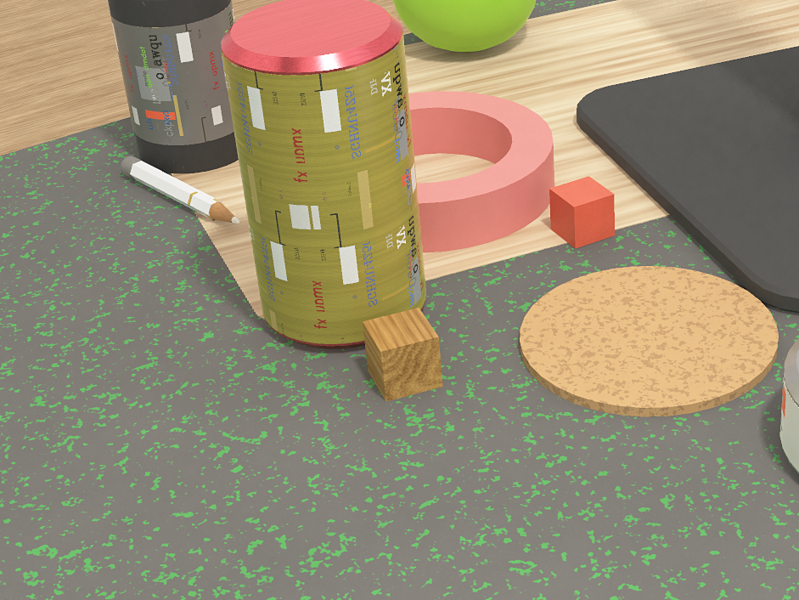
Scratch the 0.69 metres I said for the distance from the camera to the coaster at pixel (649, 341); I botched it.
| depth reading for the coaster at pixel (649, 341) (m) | 0.6 |
